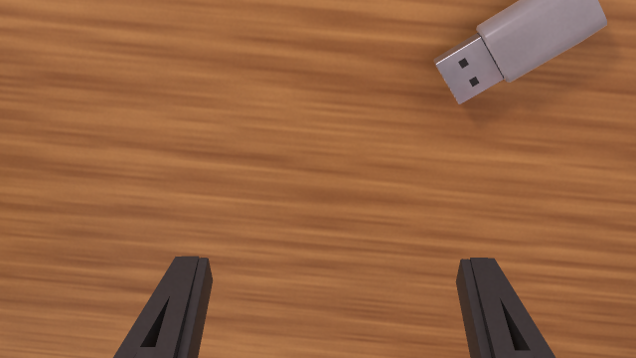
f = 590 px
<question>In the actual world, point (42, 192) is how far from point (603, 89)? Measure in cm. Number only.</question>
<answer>15.3</answer>
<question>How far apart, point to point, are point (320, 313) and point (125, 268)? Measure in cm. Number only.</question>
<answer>6.1</answer>
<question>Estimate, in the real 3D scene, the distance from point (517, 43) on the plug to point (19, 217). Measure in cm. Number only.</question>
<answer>14.4</answer>
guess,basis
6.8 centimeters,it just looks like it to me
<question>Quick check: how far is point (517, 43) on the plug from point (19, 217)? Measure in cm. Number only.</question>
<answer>14.4</answer>
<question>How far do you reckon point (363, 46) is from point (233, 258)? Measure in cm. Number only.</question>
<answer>7.3</answer>
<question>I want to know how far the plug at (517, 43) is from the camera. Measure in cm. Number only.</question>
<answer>13.4</answer>
